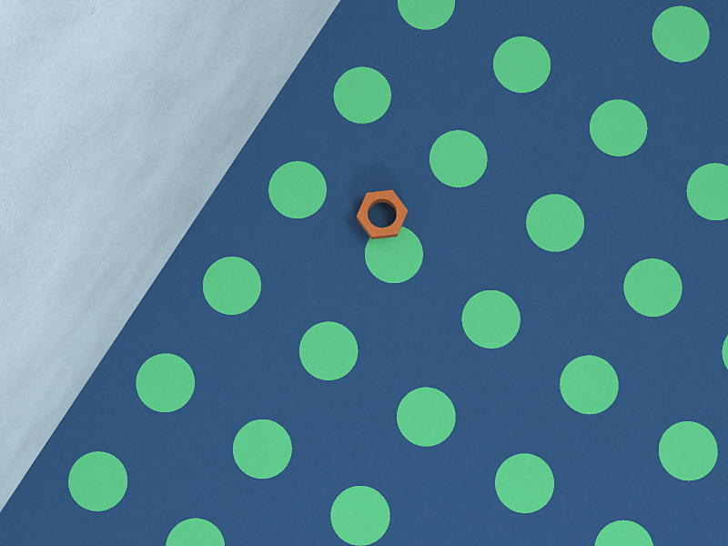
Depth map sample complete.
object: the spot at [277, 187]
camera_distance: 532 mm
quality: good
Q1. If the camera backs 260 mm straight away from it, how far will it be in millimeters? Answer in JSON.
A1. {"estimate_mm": 792}

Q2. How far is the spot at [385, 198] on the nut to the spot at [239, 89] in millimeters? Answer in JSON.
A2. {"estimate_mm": 83}

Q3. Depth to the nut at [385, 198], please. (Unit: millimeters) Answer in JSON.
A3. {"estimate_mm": 522}

